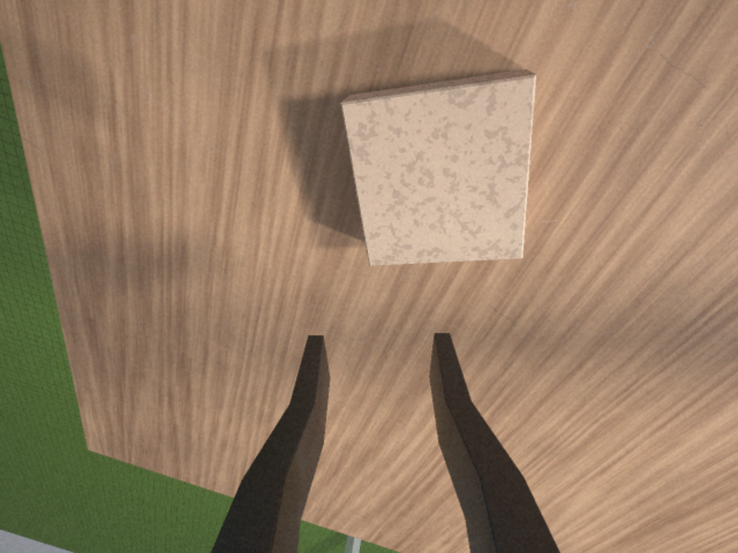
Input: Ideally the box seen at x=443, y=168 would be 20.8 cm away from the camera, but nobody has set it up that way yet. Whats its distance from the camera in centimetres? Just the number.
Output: 15.4
